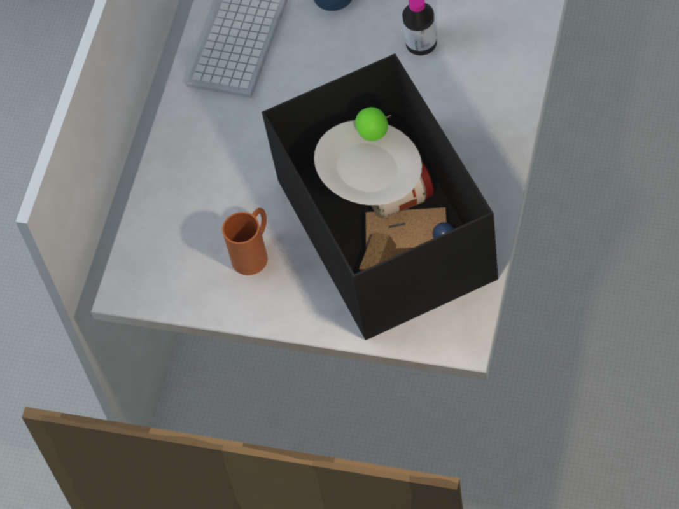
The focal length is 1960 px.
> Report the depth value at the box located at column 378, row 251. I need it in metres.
about 3.41 meters
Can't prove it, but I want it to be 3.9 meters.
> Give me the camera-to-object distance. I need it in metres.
about 3.41 meters
